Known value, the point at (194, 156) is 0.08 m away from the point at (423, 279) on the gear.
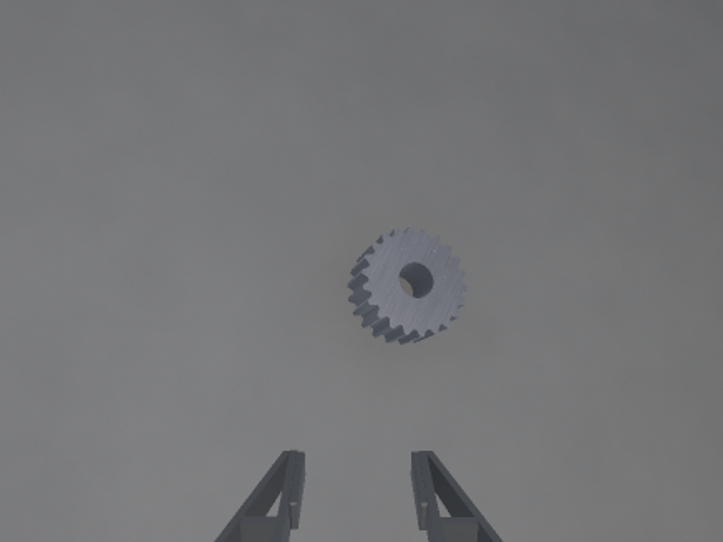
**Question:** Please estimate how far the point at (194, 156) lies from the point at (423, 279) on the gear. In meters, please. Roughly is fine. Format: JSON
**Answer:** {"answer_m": 0.08}

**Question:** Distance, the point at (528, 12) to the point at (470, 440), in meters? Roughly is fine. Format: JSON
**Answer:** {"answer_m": 0.18}

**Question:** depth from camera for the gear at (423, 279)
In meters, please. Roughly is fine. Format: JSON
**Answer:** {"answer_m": 0.16}

